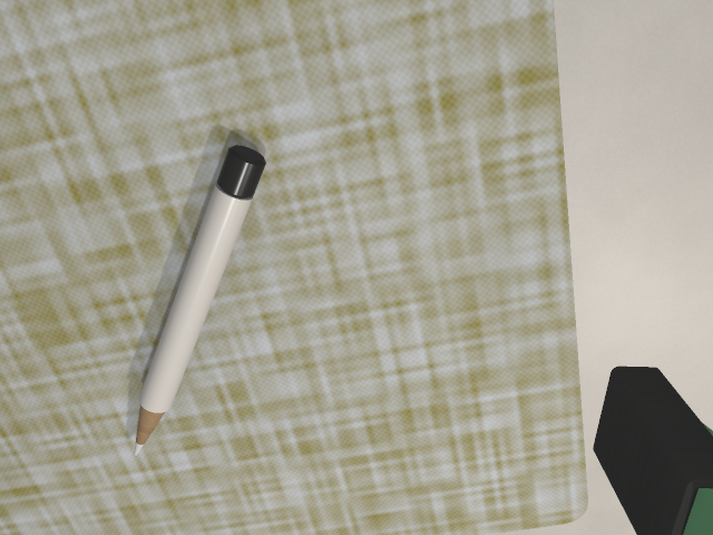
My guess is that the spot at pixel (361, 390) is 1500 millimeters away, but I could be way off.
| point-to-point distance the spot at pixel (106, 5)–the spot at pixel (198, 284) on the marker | 81 millimeters |
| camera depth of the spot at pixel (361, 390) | 216 millimeters |
